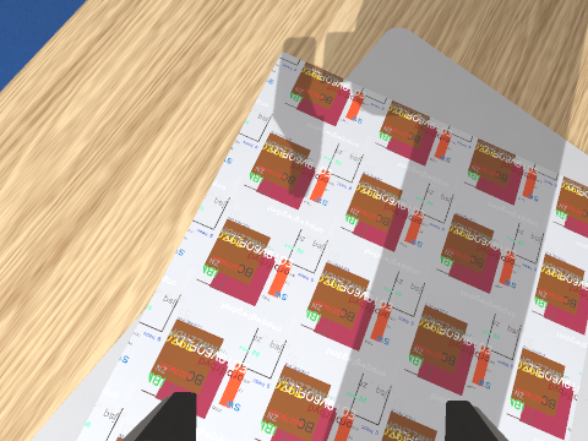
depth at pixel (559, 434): 25.1 centimetres
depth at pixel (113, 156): 27.1 centimetres
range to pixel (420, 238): 27.6 centimetres
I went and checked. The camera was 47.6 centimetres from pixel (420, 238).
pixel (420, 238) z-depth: 47.6 centimetres
